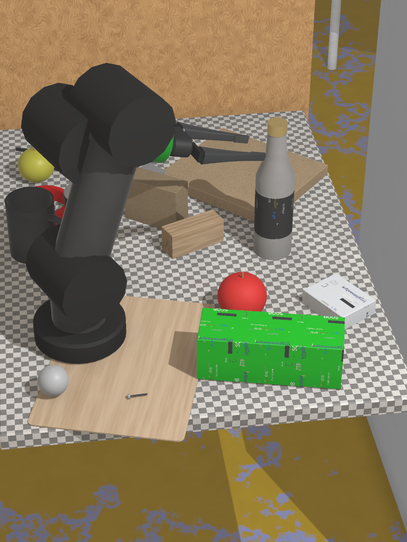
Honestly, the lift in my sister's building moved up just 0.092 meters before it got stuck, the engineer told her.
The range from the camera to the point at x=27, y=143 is 2.3 meters.
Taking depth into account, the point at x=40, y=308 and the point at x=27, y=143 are 0.5 meters apart.
